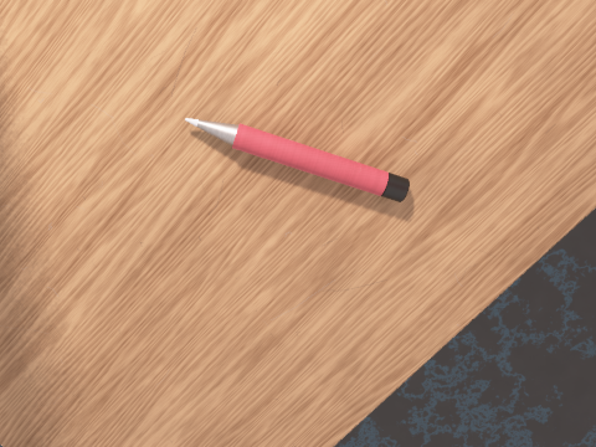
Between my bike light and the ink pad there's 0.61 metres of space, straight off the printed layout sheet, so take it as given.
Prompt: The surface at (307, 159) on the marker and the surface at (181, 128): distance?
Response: 0.084 metres

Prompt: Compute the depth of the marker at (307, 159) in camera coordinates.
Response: 0.383 metres

